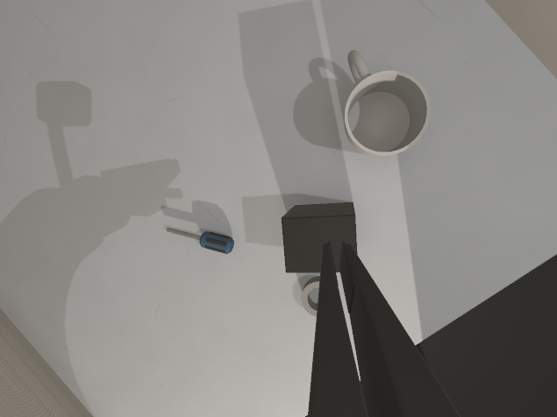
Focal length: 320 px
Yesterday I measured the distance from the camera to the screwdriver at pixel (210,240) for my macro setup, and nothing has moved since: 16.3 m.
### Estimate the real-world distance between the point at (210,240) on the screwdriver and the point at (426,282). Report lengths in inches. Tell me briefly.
Estimated: 10.9 in.

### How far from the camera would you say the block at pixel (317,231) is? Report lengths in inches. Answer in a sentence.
Its depth is about 12.4 in.

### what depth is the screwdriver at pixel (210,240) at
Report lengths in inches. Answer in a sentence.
That 16.3 m doesn't fit this picture. I'd estimate 16.3 in.

